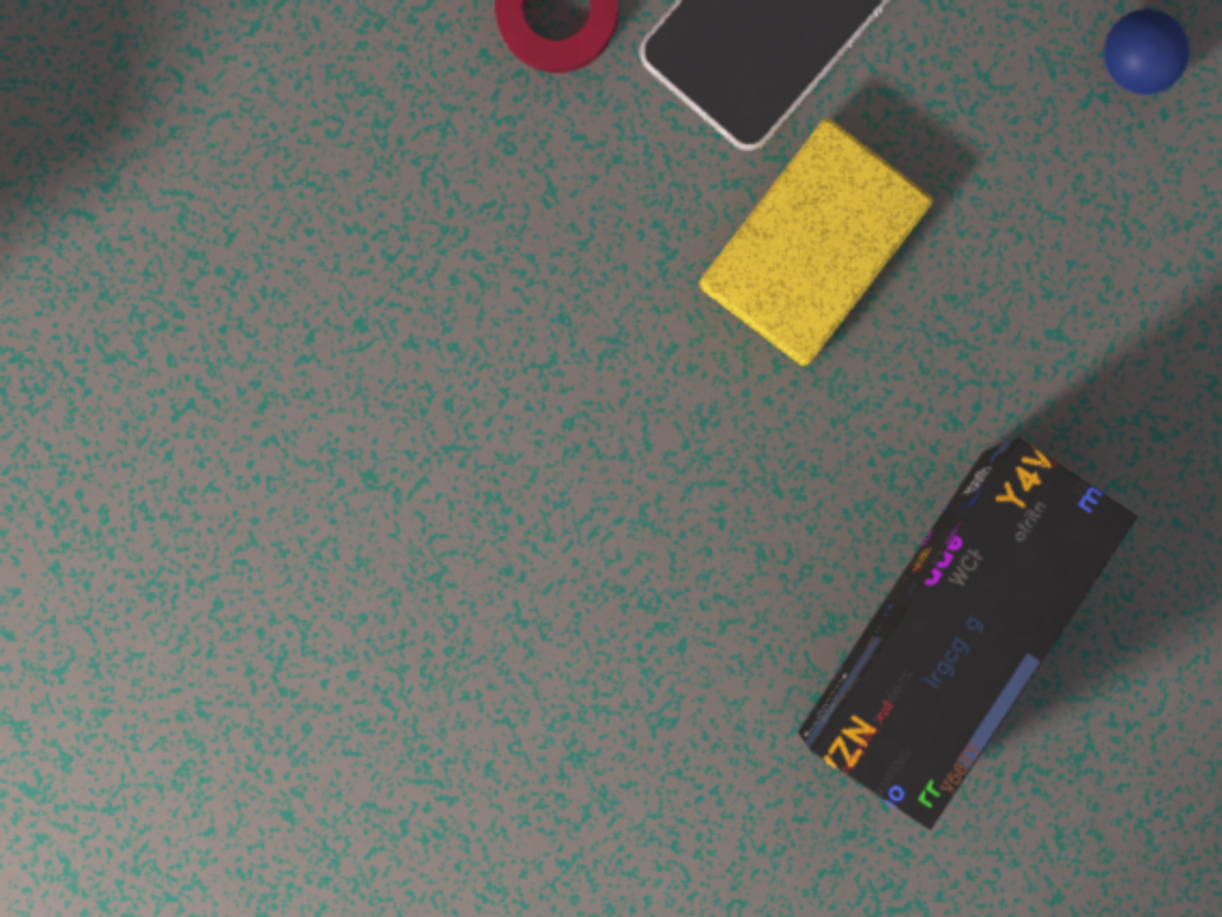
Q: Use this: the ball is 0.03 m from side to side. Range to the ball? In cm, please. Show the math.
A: Physical size ≈ 3.0 cm, as given
Opposite edges: (1116, 81), (1175, 22)
Size in the image = √((1175 - 1116)² + (81 - 22)²) = 83 px
Focal length ≈ 3600 px
Distance = focal length × physical size / size in the image = 3600 × 3.0 / 83 = 130.1 cm
